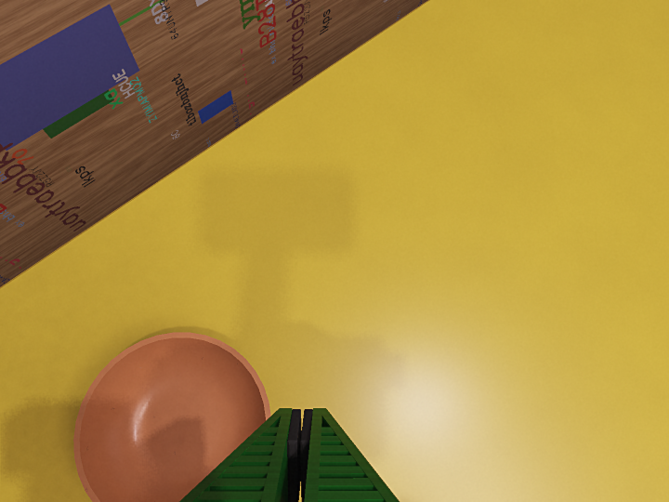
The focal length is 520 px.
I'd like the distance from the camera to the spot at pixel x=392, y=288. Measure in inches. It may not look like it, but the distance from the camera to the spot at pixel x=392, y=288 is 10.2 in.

10.2 in

